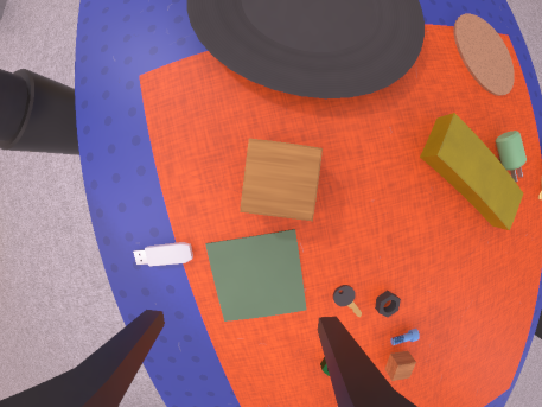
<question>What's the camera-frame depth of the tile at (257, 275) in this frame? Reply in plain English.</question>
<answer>In camera coordinates, the tile at (257, 275) has a depth of 194 mm.</answer>
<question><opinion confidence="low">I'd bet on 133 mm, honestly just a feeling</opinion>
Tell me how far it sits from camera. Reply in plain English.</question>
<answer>The range from the camera to the tile at (257, 275) is 194 mm.</answer>
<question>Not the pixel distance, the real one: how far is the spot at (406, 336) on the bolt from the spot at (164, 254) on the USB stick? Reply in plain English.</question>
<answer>The spot at (406, 336) on the bolt and the spot at (164, 254) on the USB stick are 227 mm apart.</answer>
